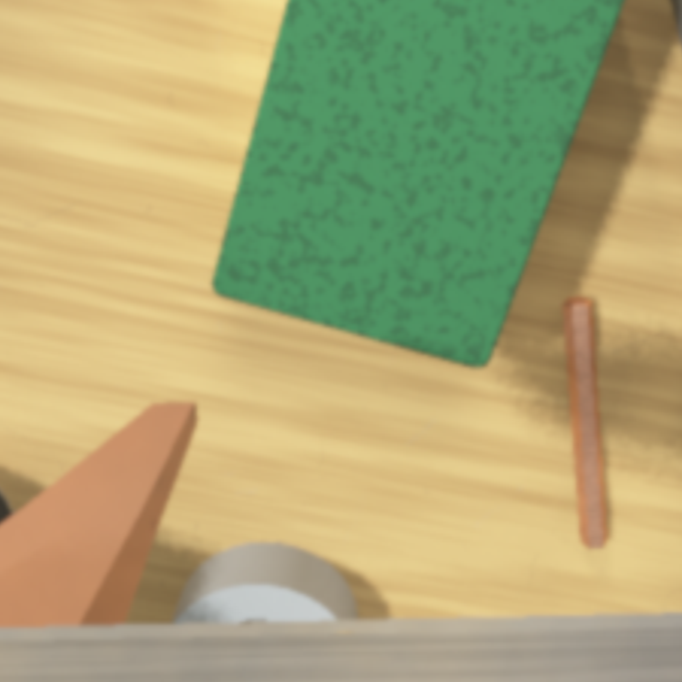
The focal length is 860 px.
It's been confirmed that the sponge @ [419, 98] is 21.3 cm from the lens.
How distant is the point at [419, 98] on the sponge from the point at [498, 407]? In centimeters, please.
12.9
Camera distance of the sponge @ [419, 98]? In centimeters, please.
21.3
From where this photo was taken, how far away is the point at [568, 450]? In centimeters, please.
30.8
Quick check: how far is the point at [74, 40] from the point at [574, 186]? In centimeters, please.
16.3
